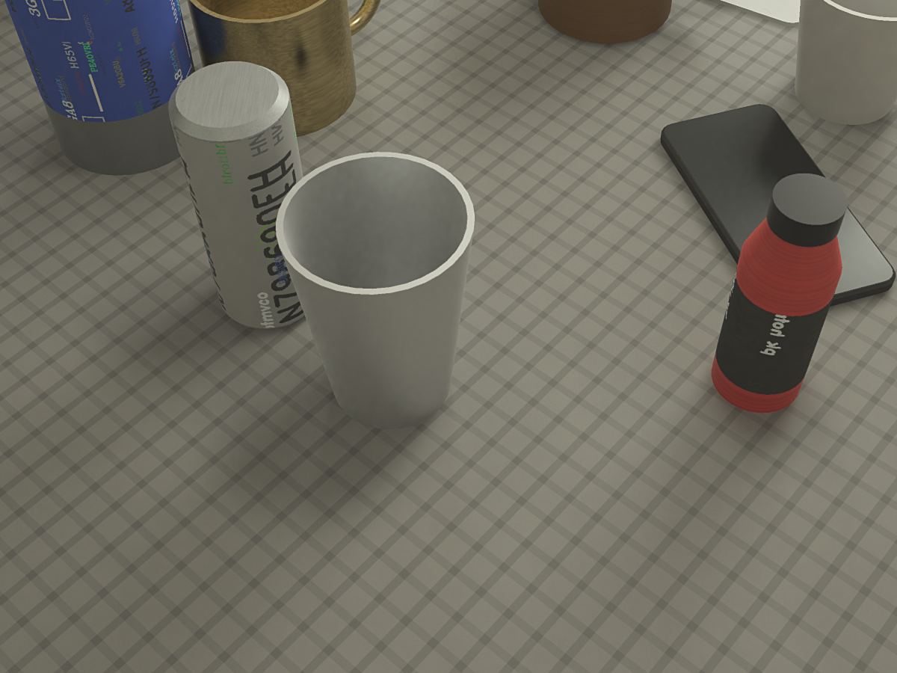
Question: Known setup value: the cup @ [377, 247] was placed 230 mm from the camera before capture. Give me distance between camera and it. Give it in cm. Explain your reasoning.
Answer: Depth ~ 23.0 cm (from the question)
Answer: 23.0 cm
